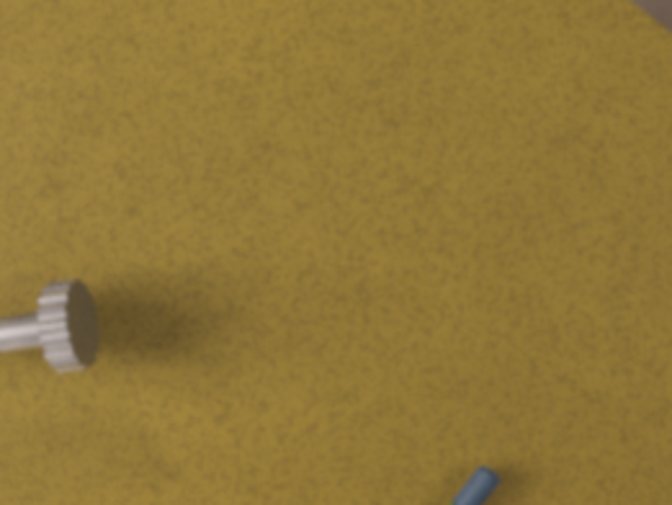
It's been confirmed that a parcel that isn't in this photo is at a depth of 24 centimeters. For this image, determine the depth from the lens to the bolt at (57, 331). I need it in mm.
161 mm.

